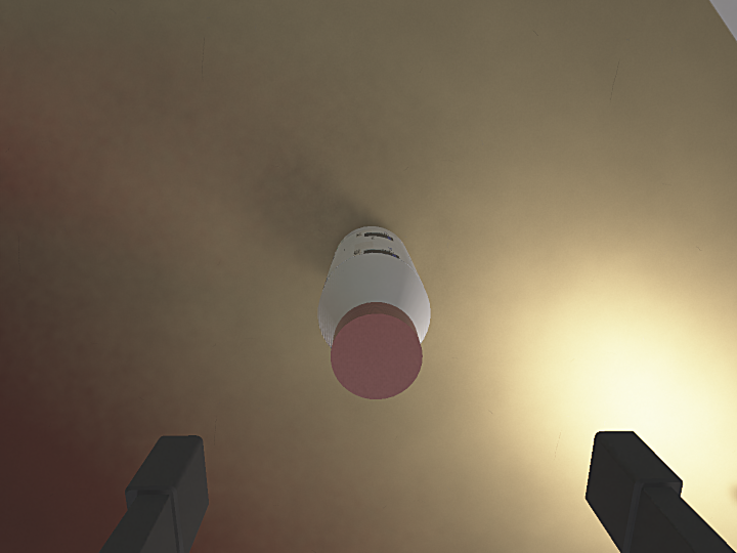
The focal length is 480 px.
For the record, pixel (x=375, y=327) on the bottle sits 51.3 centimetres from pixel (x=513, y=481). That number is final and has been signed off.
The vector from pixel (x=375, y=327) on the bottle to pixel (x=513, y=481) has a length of 51.3 centimetres.
